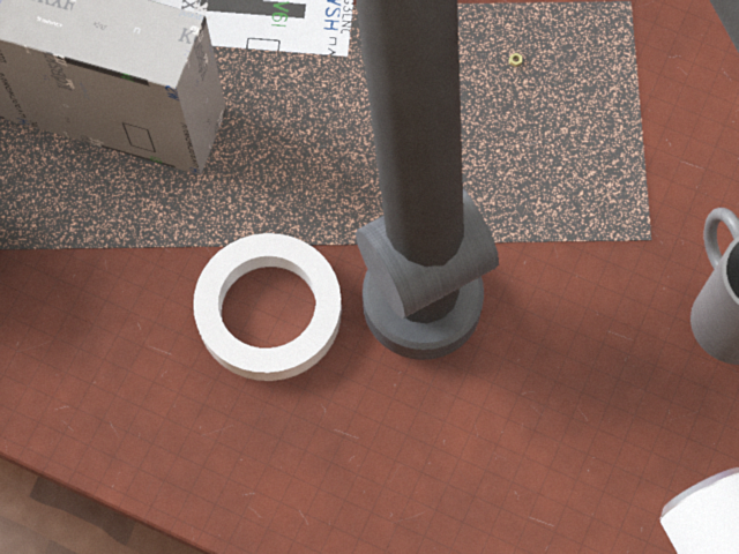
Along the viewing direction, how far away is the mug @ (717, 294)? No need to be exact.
Around 105 centimetres
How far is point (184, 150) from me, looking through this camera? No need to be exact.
Around 114 centimetres
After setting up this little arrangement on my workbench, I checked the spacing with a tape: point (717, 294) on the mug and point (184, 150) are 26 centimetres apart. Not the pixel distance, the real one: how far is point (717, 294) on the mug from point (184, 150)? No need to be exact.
26 centimetres
